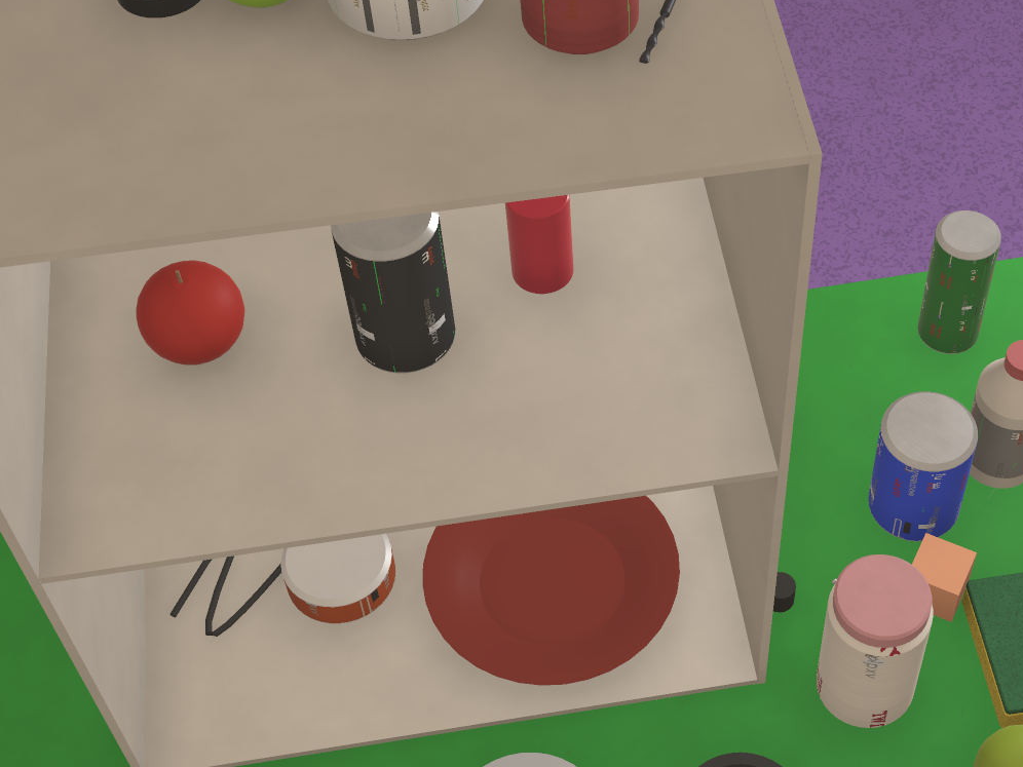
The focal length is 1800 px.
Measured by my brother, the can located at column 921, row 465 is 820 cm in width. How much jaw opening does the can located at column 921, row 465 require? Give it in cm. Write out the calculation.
820 cm can't be right, so I'll go by the picture.
Distance ≈ 137.5 cm
Opposite edges: (876, 454), (968, 478)
Size in pixels = √((968 − 876)² + (478 − 454)²) = 95 px
Actual size = distance × size in pixels / focal length = 137.5 × 95 / 1800 = 7.3 cm
